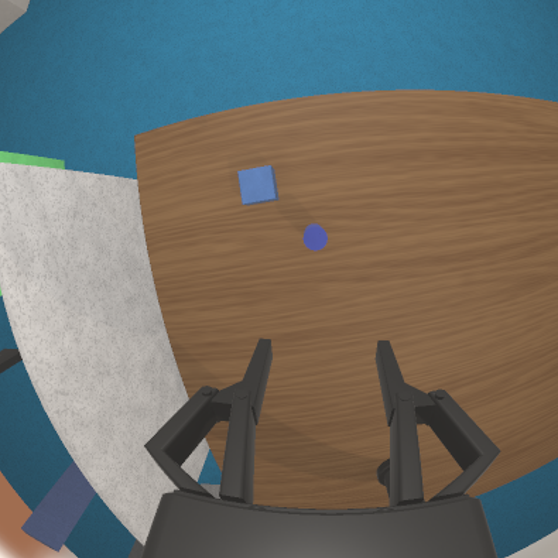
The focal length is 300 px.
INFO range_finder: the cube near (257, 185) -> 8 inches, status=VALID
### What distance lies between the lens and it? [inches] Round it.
No need to estimate: it's 8 inches.

